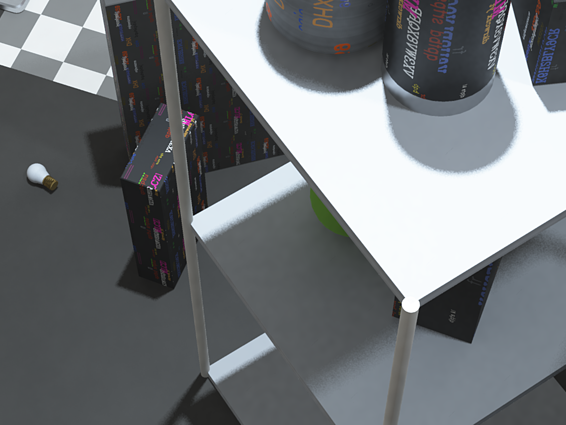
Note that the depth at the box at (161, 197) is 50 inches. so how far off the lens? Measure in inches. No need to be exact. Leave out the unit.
50
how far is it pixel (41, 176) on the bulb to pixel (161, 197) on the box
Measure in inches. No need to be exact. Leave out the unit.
10
